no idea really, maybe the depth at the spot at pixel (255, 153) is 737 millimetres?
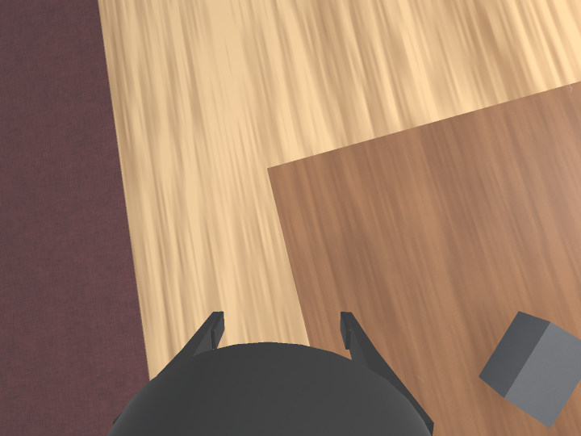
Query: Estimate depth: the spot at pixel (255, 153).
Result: 175 millimetres
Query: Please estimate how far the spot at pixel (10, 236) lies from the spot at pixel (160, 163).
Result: 1271 millimetres
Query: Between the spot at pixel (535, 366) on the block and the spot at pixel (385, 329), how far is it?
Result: 66 millimetres
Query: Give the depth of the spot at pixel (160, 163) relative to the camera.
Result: 182 millimetres
